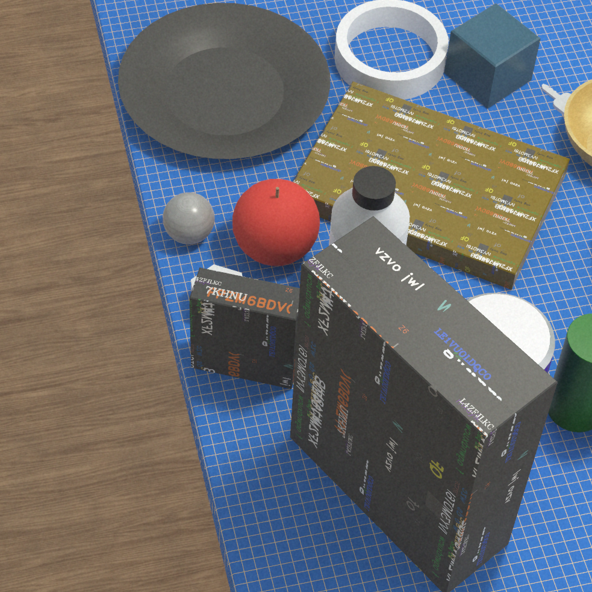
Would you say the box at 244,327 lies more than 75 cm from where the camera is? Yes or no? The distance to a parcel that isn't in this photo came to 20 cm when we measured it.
Yes

